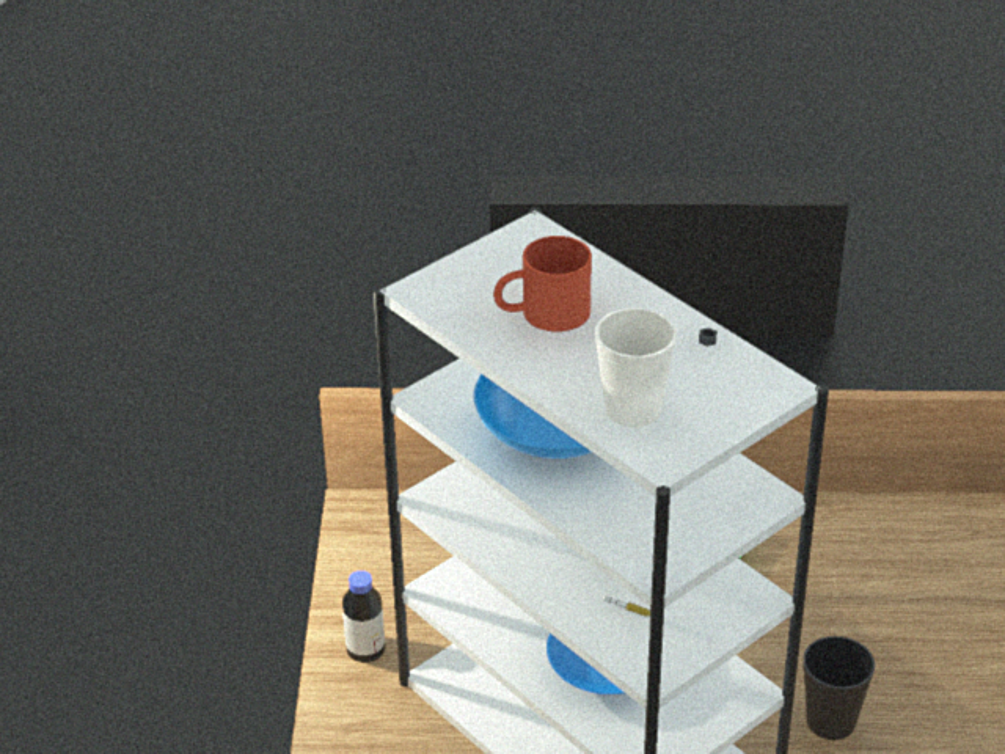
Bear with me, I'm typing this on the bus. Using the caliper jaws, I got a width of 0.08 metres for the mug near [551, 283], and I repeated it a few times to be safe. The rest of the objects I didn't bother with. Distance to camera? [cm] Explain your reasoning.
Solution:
Real size = 8.0 cm (as stated)
Opposite edges: (497, 283), (591, 283)
Size in the image = 591 - 497 = 94 px
Focal length ≈ 2020 px
Depth = focal length × real size / size in the image = 2020 × 8.0 / 94 = 171.9 cm
